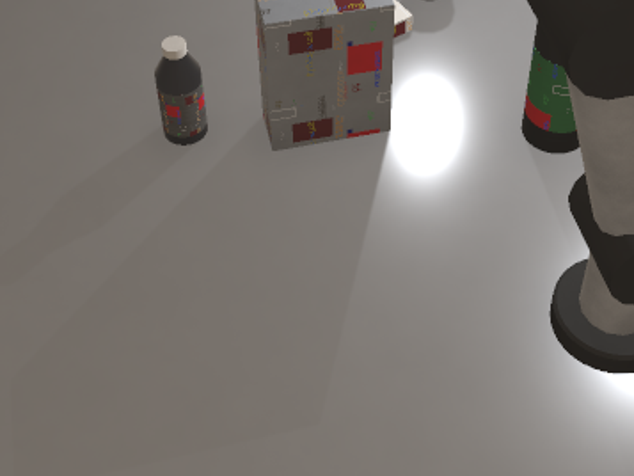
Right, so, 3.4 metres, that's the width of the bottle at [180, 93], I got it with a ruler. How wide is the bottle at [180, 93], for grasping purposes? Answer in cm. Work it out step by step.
3.4 metres can't be right, so I'll go by the picture.
Depth ≈ 145.3 cm
Edge pixels: (159, 93), (201, 87)
Size in the image = √((201 − 159)² + (93 − 87)²) = 42 px
Focal length ≈ 1150 px
Physical size = depth × size in the image ÷ focal length = 145.3 × 42 ÷ 1150 = 5.3 cm
